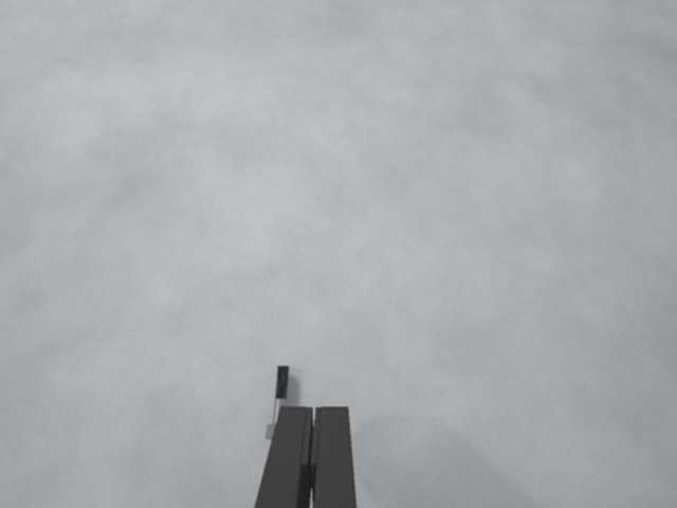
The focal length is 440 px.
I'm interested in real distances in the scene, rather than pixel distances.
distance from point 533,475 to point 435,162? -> About 14.6 centimetres
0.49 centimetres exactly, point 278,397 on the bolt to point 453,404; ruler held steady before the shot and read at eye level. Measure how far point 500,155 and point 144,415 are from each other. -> About 20.5 centimetres
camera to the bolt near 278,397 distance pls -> About 16.7 centimetres
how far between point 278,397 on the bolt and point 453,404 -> About 6.8 centimetres, going by the photo. Is 0.49 centimetres a typo?
